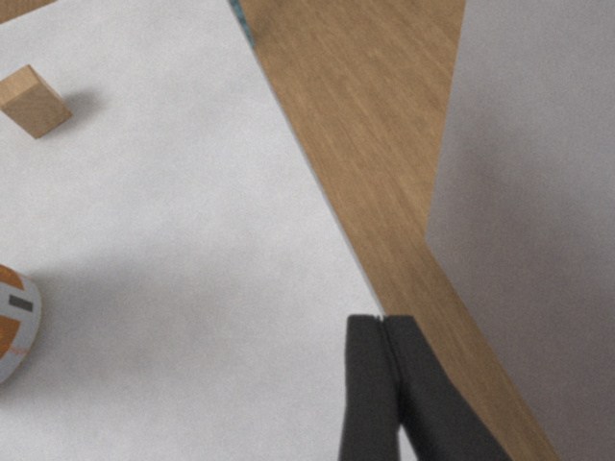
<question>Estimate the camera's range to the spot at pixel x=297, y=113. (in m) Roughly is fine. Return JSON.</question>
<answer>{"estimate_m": 1.51}</answer>
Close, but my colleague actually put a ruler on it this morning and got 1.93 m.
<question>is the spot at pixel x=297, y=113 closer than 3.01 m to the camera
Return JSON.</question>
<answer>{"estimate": true}</answer>
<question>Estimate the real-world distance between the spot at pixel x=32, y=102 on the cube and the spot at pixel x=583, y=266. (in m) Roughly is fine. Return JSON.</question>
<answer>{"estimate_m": 0.8}</answer>
